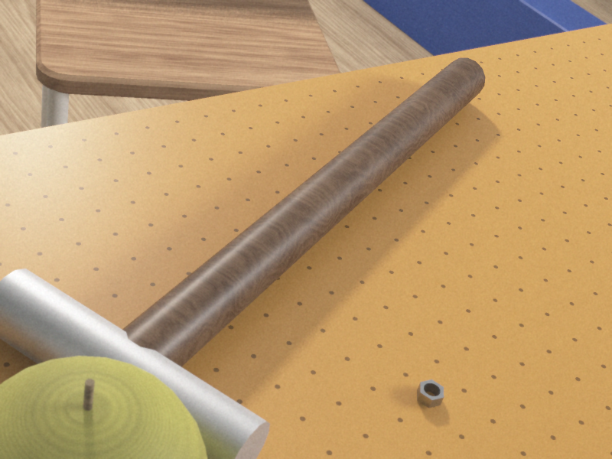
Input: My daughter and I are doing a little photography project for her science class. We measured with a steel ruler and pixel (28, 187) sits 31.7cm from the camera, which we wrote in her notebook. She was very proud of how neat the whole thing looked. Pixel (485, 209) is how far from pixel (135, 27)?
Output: As the crow flies, pixel (135, 27) to pixel (485, 209) is 74.4cm.
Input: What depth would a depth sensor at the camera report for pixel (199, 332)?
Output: The z-distance from the camera to pixel (199, 332) is 26.2cm.
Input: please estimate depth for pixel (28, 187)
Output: Pixel (28, 187) is at a depth of 31.7cm.
